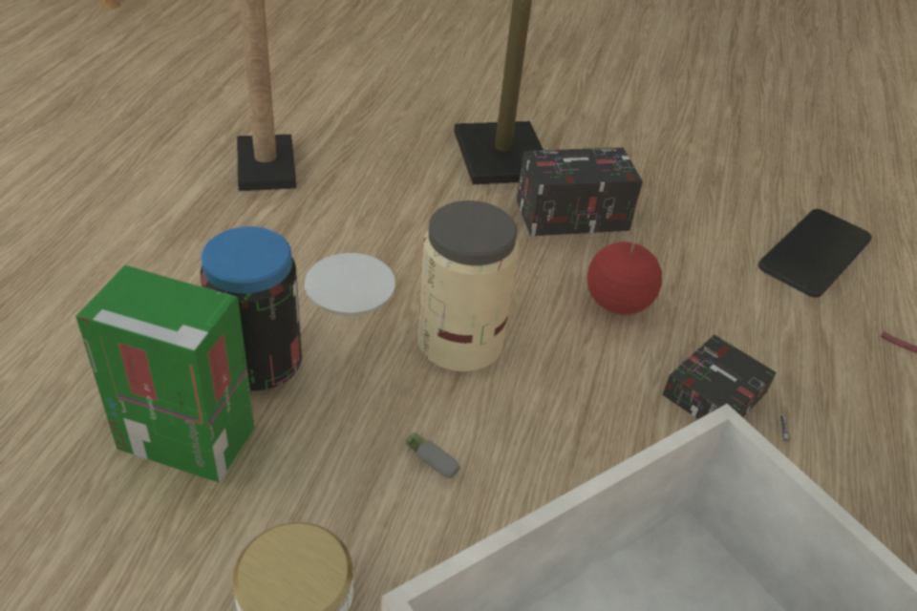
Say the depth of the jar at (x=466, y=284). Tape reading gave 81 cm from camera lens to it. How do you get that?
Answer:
Depth = 81.0 cm (from the question)
So the depth is 81.0 cm.
